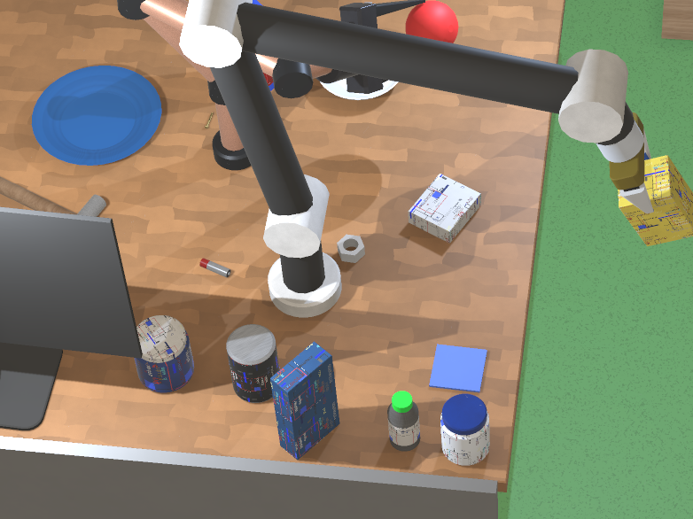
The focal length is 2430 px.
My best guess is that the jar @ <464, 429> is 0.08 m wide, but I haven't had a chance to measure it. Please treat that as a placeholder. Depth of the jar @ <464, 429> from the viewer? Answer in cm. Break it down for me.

Physical span ≈ 6.8 cm
Endpoints: (441, 430), (488, 428)
Apparent span = √((488 - 441)² + (430 - 428)²) = 47 px
Distance from the camera = focal length × physical span / apparent span = 2430 × 6.8 / 47 = 351.6 cm
